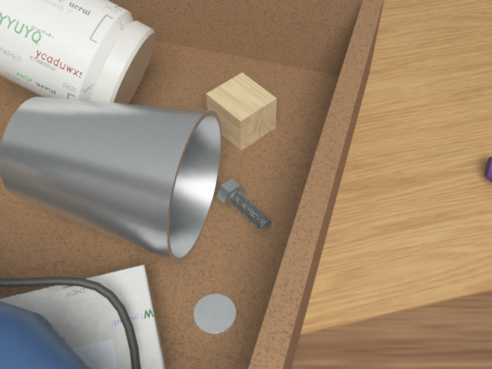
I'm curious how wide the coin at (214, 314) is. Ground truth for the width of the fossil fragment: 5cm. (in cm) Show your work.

Depth ~ 33.3 cm
Endpoints: (193, 314), (236, 314)
Apparent size = 236 - 193 = 43 px
Focal length ~ 590 px
Real size = depth * apparent size / focal length = 33.3 * 43 / 590 = 2.4 cm
